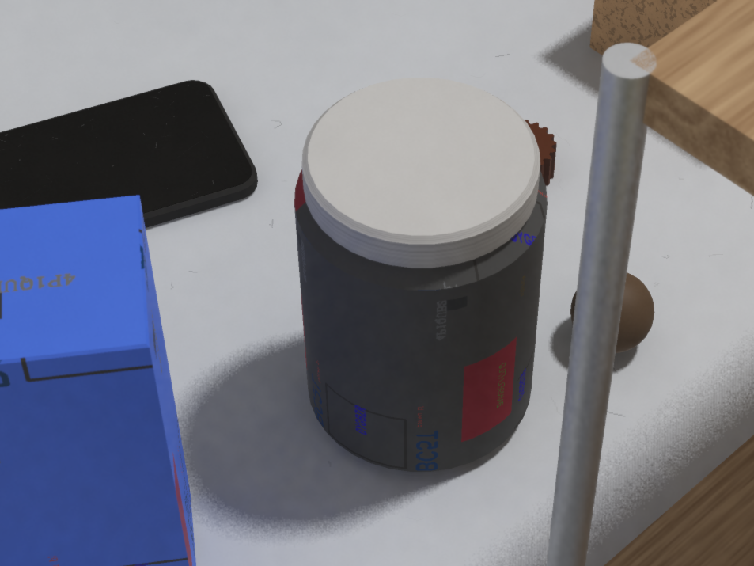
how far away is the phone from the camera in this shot 72.9 centimetres
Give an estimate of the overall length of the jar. 14.3 centimetres
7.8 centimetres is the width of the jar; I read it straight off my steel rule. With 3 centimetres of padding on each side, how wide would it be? 13.8 centimetres
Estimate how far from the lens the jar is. 52.4 centimetres
